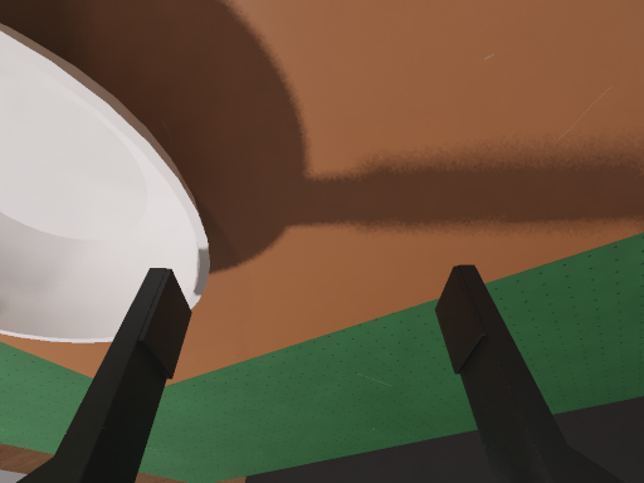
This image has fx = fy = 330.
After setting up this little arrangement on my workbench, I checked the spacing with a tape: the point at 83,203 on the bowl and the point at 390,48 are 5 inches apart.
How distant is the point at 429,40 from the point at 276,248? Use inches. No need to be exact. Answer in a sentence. I get 4 inches.
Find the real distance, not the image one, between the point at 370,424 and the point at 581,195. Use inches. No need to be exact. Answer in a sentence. It comes to 12 inches.
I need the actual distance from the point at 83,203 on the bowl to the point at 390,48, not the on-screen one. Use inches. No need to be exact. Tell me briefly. According to the information above, 5 inches.
